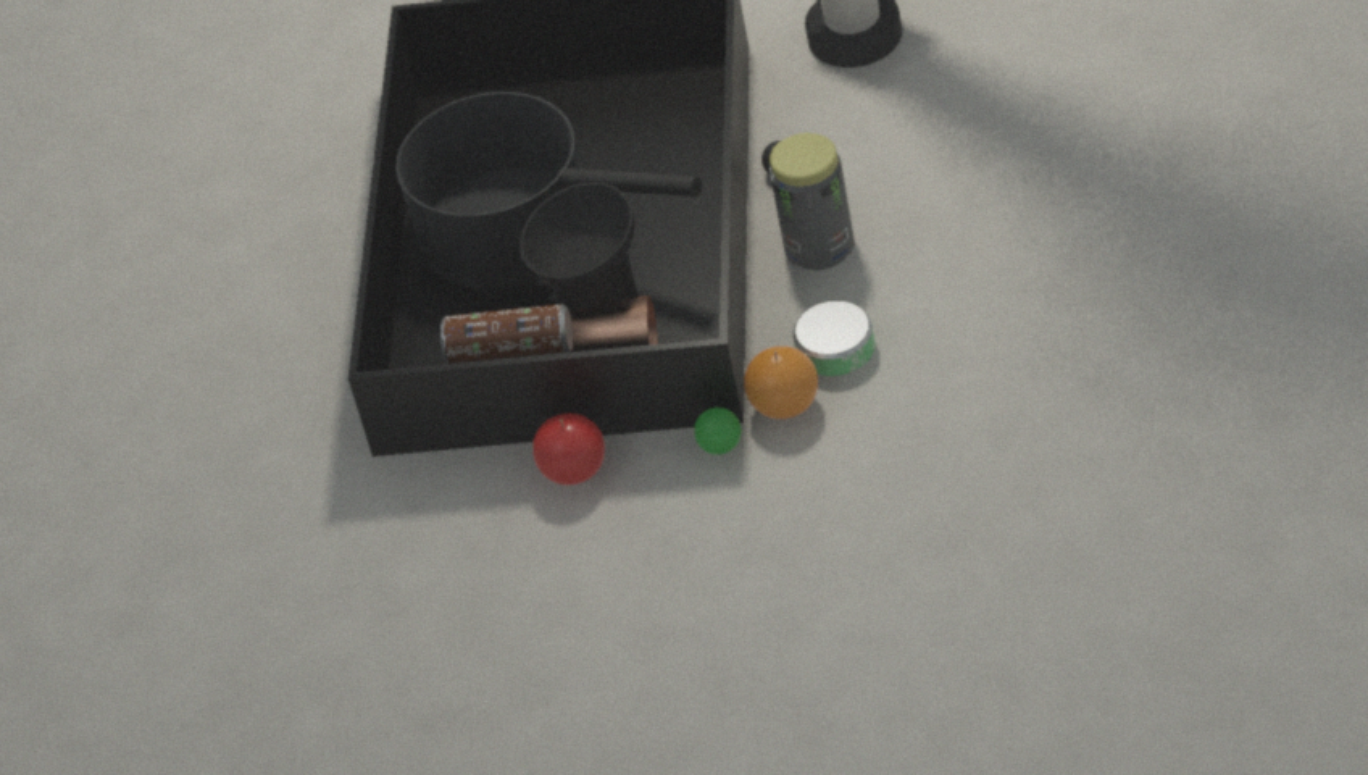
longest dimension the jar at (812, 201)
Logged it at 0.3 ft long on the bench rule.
It's 0.3 ft, as stated.
